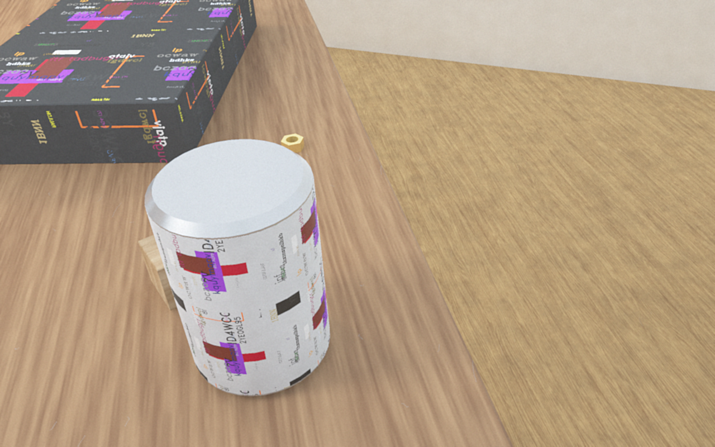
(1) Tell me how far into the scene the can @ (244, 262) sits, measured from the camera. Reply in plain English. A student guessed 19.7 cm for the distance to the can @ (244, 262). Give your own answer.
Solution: I'd say 25.1 cm.
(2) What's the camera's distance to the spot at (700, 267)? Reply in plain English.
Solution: Depth: 168.3 cm.
